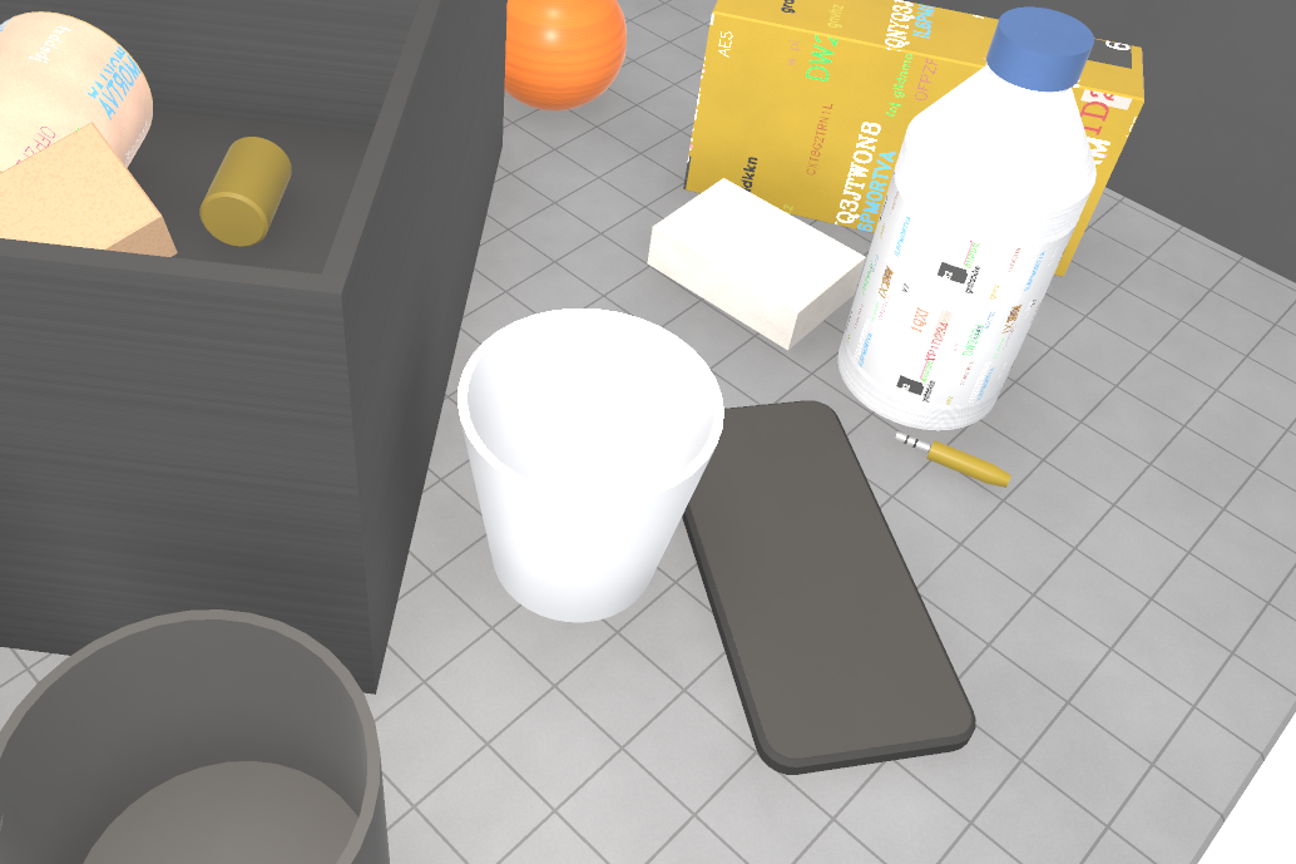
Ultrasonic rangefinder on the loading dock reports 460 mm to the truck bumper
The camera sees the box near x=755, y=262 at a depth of 518 mm.
